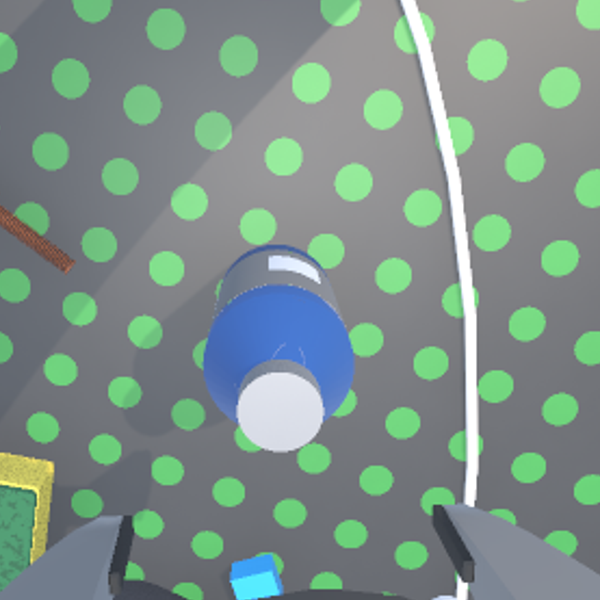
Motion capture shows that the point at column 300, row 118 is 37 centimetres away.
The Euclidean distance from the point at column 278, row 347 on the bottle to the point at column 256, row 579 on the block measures 21 centimetres.
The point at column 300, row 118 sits 37 centimetres from the camera.
